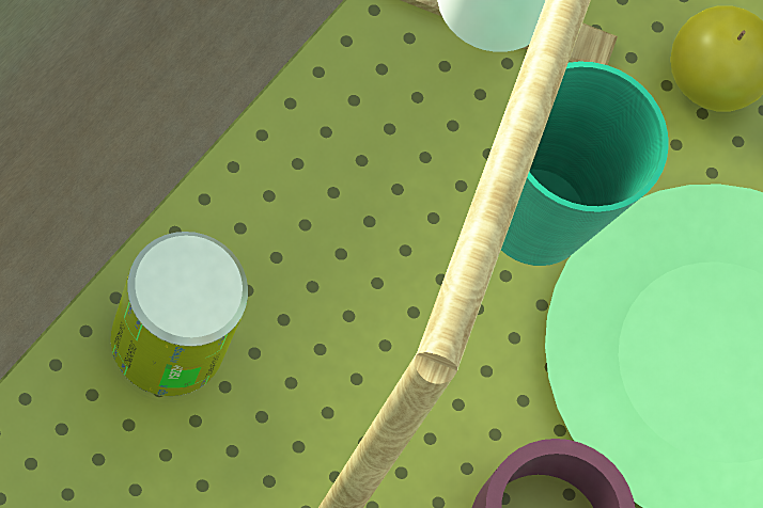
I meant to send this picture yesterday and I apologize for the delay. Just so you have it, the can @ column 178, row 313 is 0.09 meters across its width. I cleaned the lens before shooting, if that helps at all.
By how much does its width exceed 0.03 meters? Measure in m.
0.06 meters.
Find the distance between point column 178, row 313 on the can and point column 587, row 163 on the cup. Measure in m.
~0.38 meters.
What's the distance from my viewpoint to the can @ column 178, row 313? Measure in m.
~2.26 meters.
